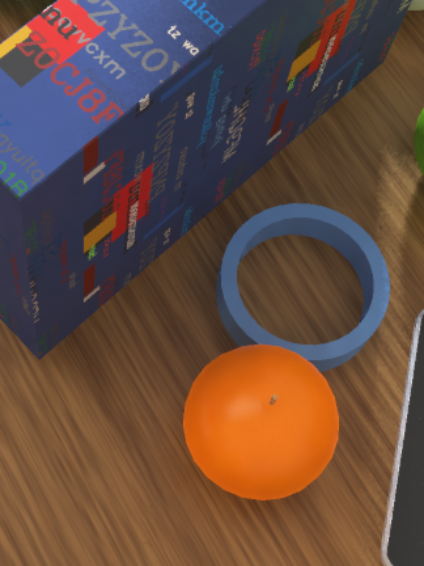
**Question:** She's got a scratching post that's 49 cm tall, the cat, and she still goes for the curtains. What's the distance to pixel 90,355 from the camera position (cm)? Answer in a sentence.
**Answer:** Measured from the camera, pixel 90,355 is 61.3 cm away.

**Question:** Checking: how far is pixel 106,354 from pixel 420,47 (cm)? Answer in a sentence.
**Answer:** The segment joining pixel 106,354 and pixel 420,47 has a length of 28.5 cm.

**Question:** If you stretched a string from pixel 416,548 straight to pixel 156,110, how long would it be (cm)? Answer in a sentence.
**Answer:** From pixel 416,548 to pixel 156,110 it is 27.6 cm.

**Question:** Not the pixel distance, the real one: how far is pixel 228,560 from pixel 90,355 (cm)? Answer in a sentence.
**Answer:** Taking depth into account, pixel 228,560 and pixel 90,355 are 13.3 cm apart.

